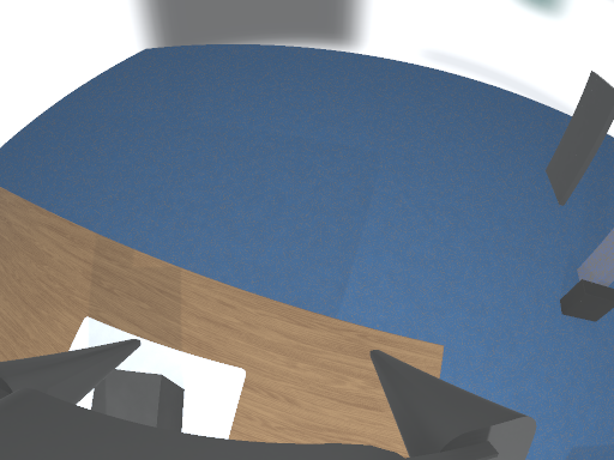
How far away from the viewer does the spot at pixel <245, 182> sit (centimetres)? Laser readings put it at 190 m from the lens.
190 m can't be right. It looks like about 194 cm.
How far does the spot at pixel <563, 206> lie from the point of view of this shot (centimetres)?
185.9 cm.
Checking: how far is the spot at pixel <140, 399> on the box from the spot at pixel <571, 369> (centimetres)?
181.4 cm.
